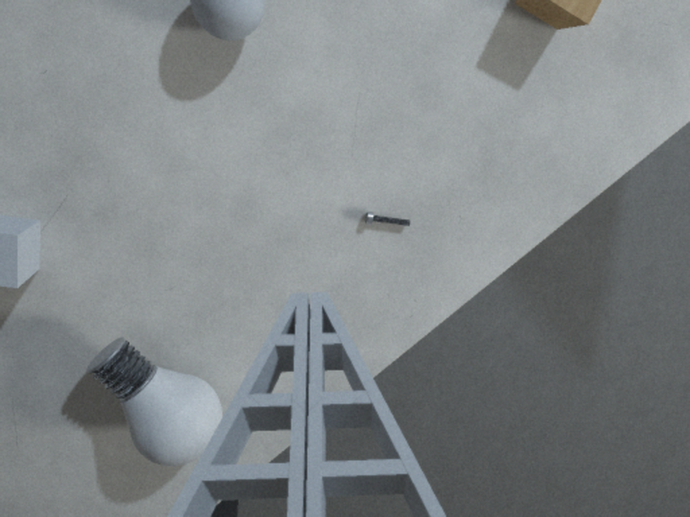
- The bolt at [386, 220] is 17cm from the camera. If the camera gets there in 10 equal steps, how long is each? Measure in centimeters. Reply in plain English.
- That would be 1.7 centimeters.
